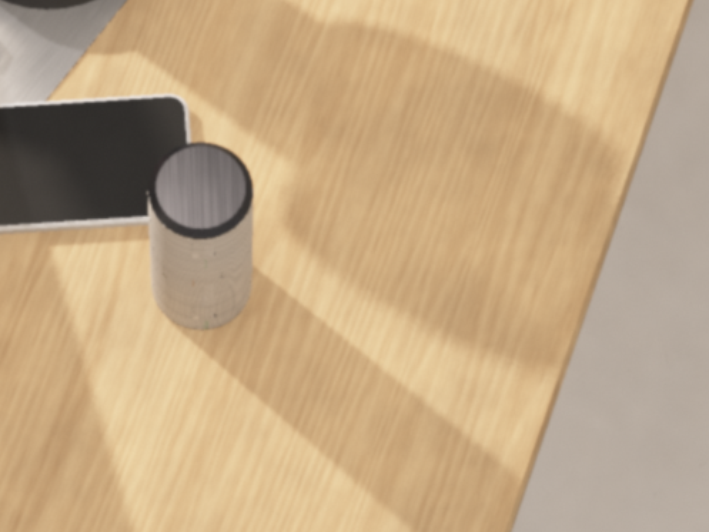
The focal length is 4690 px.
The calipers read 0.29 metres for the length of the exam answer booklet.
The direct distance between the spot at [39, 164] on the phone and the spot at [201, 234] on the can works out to 0.17 metres.
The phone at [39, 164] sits 2.49 metres from the camera.
